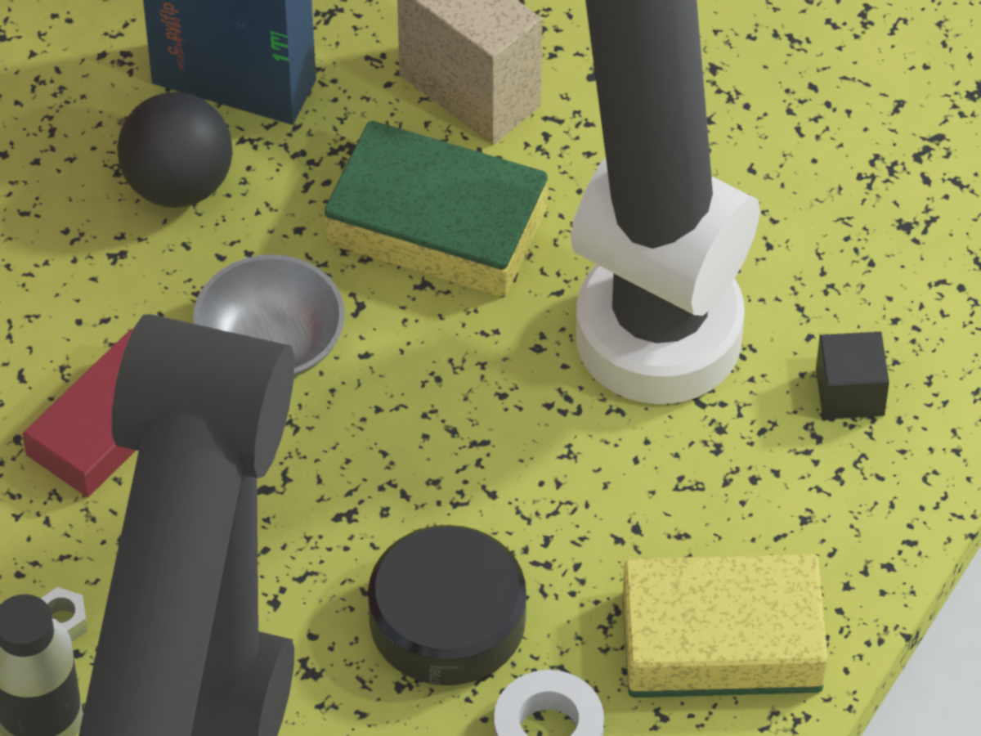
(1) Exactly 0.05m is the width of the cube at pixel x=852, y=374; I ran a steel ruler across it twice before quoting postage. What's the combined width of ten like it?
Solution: That would be 0.5m.
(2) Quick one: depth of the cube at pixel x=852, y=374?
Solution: The depth of the cube at pixel x=852, y=374 is 2.85m.
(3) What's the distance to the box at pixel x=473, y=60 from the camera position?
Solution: The distance from the camera to the box at pixel x=473, y=60 is 2.96m.
